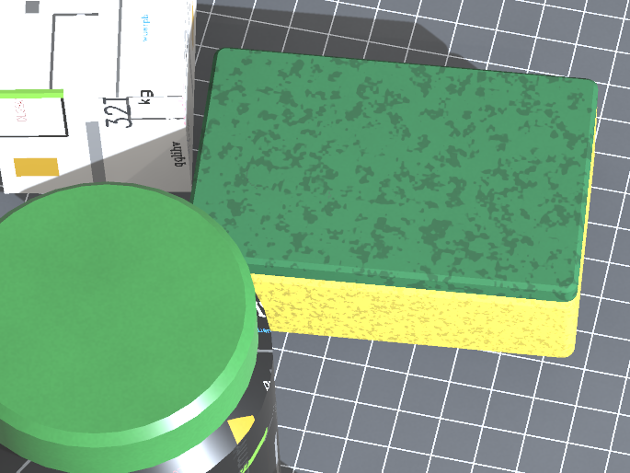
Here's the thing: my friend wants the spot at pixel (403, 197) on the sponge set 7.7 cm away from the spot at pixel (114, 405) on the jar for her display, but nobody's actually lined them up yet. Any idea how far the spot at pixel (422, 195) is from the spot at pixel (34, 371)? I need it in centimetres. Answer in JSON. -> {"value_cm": 13}
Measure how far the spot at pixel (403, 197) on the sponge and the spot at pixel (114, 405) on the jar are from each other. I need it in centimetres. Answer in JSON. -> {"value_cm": 12.4}
